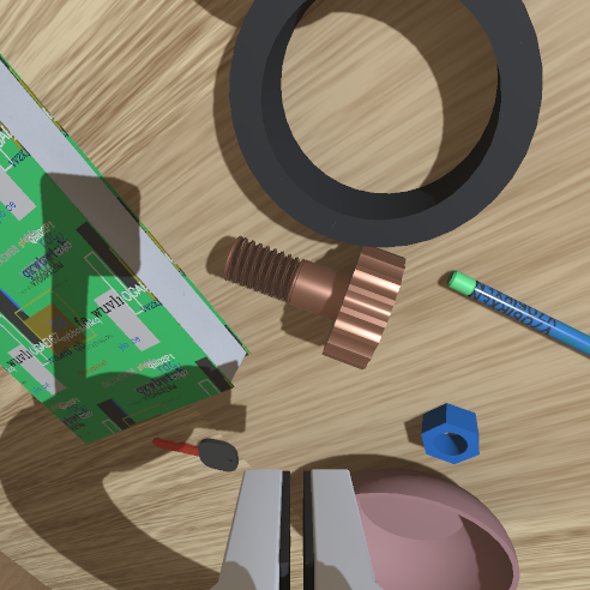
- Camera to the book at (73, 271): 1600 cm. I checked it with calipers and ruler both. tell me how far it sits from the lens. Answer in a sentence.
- I think there's been a mix-up: it looks like 24 cm, not 1600 cm.
